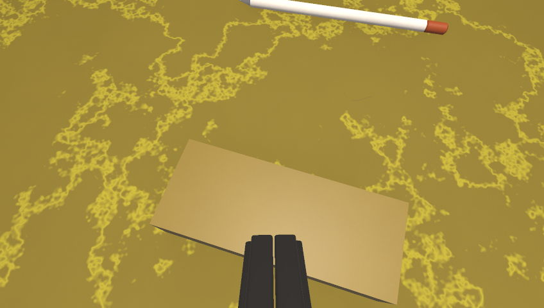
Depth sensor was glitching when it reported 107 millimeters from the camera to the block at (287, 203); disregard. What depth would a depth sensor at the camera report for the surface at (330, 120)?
Depth: 165 millimeters.
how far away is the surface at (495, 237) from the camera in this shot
The camera is 141 millimeters from the surface at (495, 237).
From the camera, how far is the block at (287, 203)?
I'd say 124 millimeters.
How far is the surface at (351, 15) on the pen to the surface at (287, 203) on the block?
My estimate is 136 millimeters.
